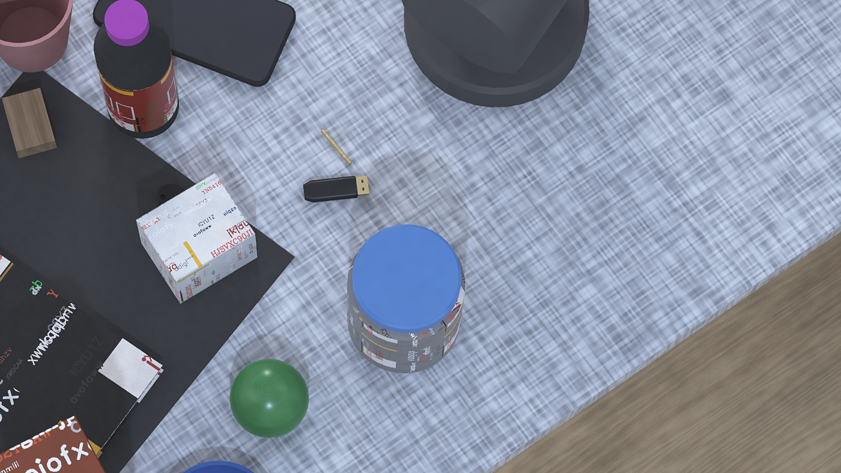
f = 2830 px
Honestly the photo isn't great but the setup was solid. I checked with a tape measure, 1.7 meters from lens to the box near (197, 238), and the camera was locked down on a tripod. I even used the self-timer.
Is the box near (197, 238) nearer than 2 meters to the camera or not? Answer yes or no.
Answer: Yes
